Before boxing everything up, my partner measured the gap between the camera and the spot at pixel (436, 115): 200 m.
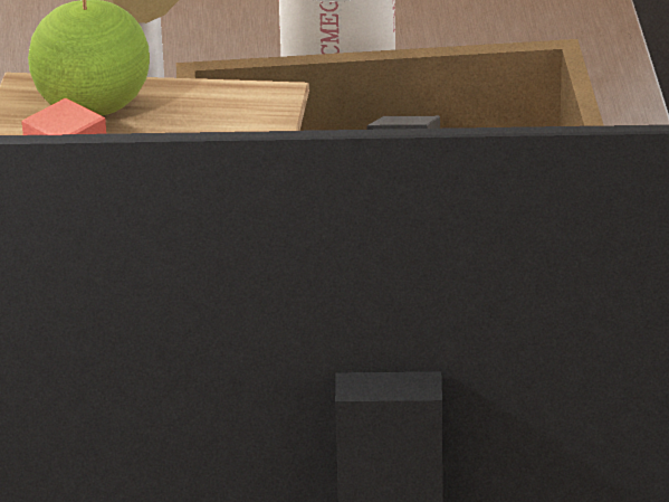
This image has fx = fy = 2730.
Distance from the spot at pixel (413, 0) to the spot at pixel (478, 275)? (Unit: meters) 0.98 m.
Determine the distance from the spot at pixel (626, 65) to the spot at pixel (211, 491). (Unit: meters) 0.88 m.
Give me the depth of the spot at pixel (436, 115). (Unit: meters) About 2.05 m, going by the photo. Is 200 m a typo?
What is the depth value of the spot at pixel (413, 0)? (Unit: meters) 2.35 m.
